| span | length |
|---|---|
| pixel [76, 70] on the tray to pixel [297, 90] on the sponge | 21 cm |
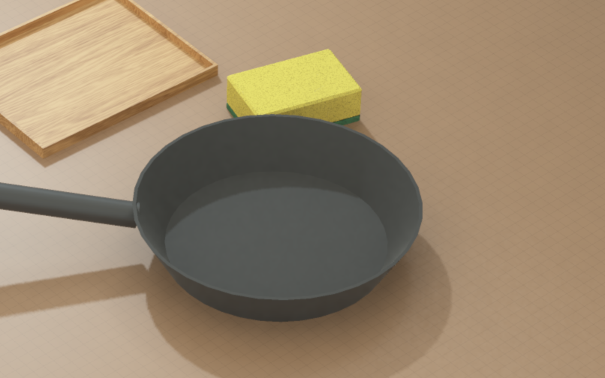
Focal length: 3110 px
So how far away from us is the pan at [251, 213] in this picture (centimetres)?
264 cm
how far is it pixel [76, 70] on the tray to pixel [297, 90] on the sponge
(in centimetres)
21 cm
